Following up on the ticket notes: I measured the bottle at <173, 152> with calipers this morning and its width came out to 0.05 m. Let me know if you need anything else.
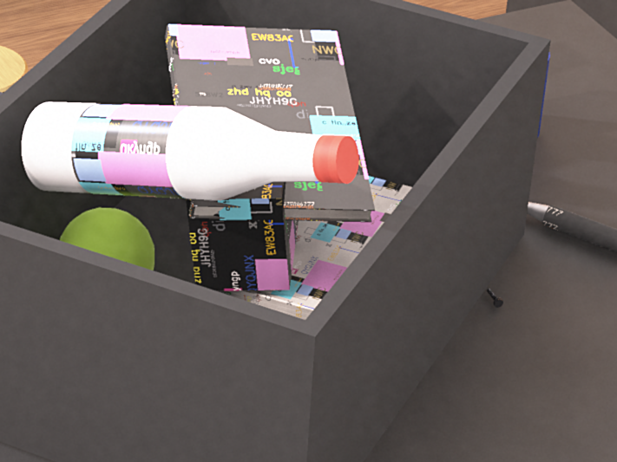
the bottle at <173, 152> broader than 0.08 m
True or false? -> false
